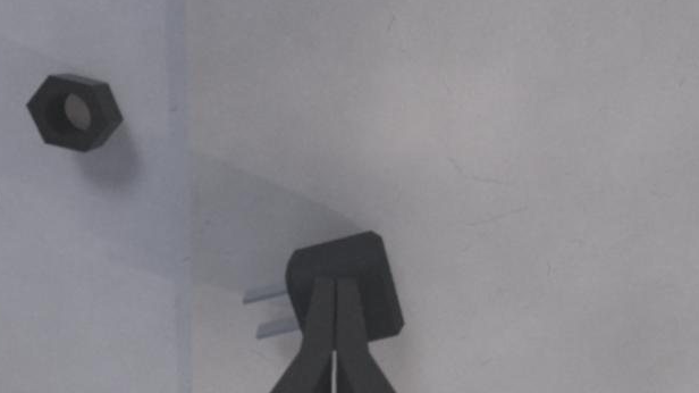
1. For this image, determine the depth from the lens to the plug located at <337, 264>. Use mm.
130 mm.
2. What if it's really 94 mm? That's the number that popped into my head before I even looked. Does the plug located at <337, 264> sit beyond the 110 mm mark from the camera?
Yes.
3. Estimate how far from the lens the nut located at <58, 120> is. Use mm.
132 mm.
